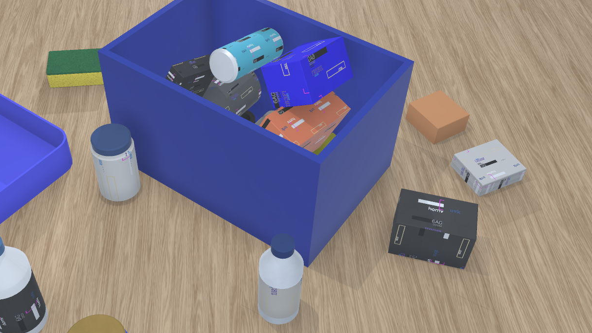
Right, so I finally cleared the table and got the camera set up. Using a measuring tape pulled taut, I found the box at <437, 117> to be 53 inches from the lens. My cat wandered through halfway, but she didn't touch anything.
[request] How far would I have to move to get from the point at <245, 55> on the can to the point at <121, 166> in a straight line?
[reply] Straight line: 11.2 inches.
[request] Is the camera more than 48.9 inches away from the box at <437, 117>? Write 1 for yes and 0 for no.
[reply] 1
